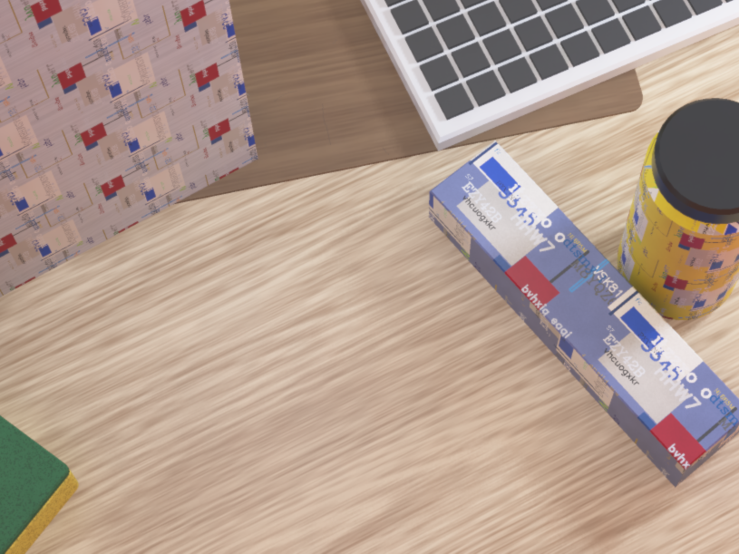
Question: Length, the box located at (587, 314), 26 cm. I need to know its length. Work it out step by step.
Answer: Real size = 26.0 cm (from the question)
No estimate is needed, so the answer is 26.0 cm.
